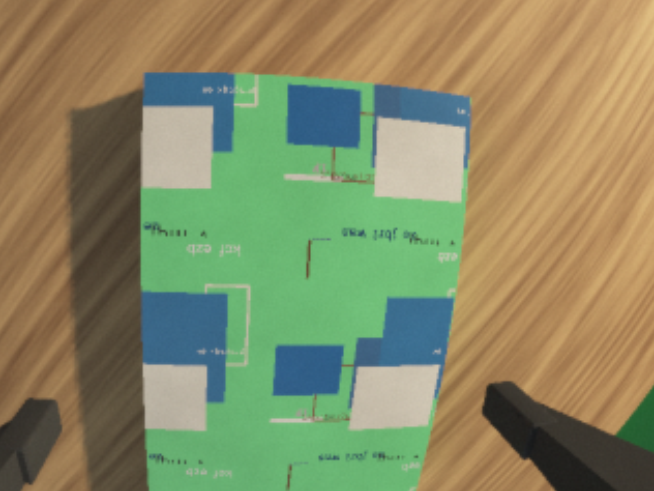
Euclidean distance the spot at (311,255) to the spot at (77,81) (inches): 5.2
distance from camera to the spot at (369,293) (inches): 8.6
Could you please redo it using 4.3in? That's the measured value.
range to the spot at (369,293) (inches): 4.3
